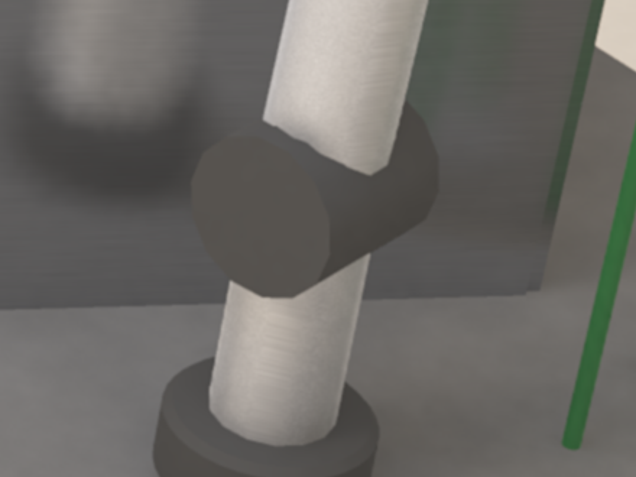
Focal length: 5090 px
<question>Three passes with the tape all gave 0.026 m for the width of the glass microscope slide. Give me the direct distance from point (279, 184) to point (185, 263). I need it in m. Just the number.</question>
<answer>0.22</answer>
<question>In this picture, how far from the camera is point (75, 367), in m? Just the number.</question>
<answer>2.28</answer>
